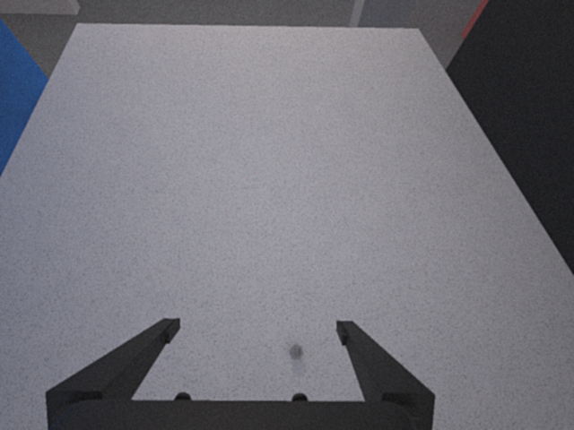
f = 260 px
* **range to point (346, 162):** 39.8 cm.
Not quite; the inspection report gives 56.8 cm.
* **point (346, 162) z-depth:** 56.8 cm.
